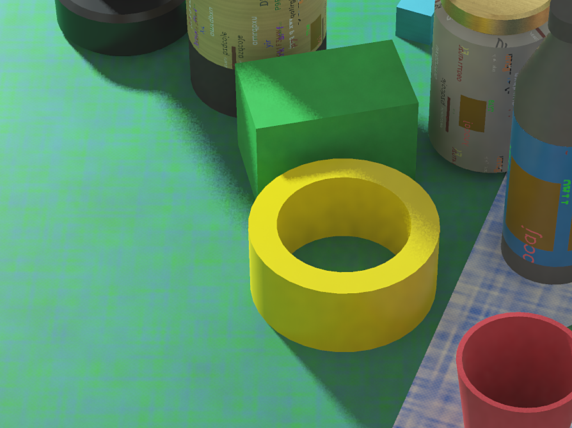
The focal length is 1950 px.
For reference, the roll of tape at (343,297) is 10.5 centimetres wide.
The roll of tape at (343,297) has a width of 10.5 centimetres.
